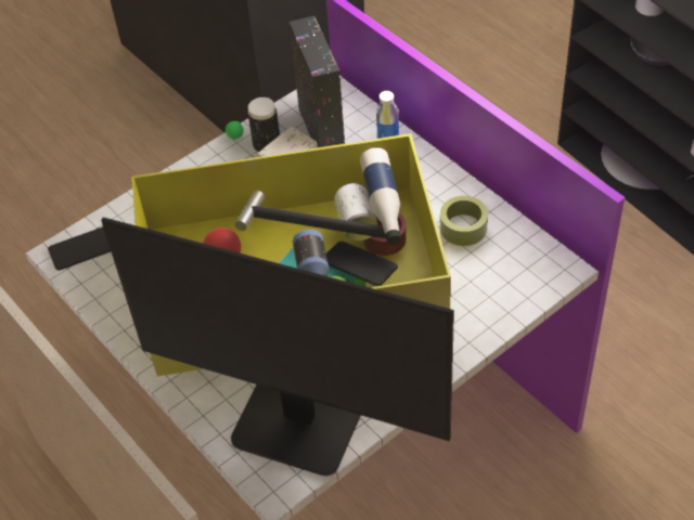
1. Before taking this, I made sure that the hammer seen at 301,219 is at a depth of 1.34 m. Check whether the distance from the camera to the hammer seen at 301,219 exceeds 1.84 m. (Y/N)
N
